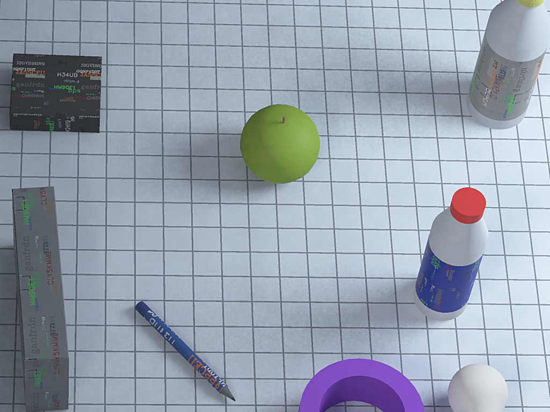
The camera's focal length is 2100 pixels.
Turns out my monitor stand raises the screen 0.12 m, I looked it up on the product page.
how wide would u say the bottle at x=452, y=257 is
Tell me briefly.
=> Approximately 0.05 m.
